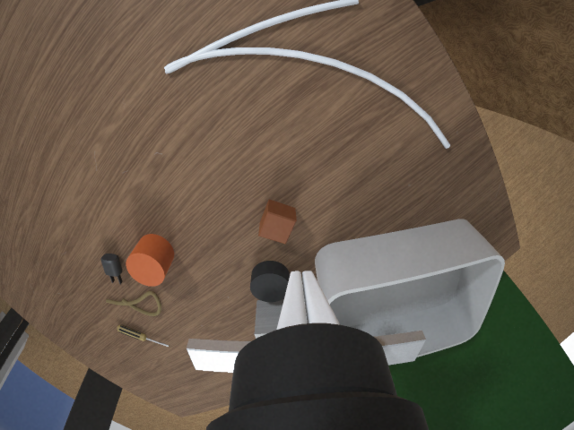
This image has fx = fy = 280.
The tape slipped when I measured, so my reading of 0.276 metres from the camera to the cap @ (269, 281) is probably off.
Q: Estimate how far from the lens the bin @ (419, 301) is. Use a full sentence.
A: The distance between the lens and the bin @ (419, 301) is 0.365 metres.
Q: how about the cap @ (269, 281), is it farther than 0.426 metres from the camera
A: no
